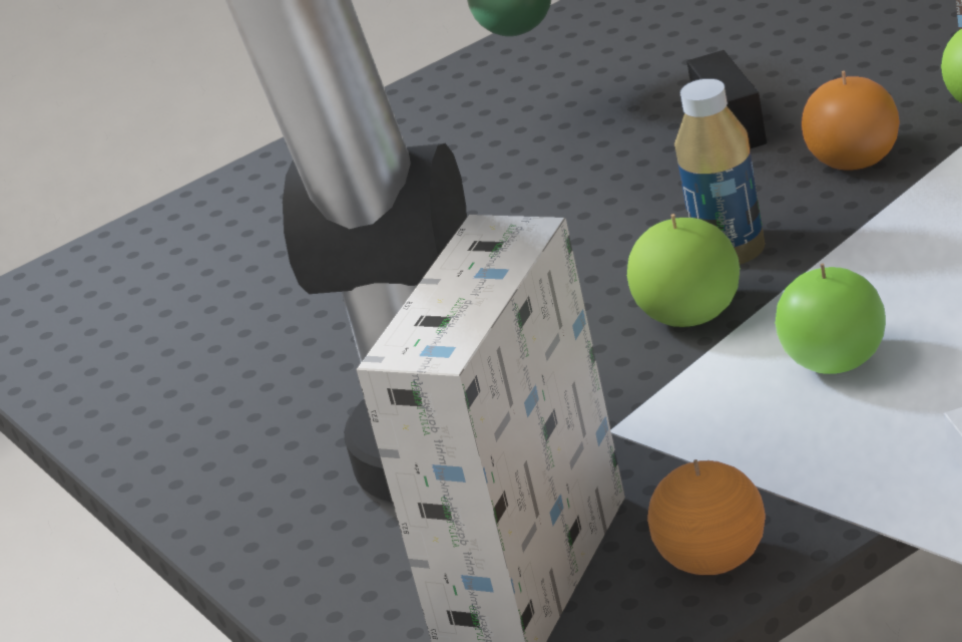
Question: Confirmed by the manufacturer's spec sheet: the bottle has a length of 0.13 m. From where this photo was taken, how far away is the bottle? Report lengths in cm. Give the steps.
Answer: Physical size ≈ 13.0 cm (your figure)
Edges: (700, 79), (728, 236)
Apparent size = √((728 − 700)² + (236 − 79)²) = 159 px
Focal length ≈ 2410 px
Depth = focal length × physical size / apparent size = 2410 × 13.0 / 159 = 197.0 cm
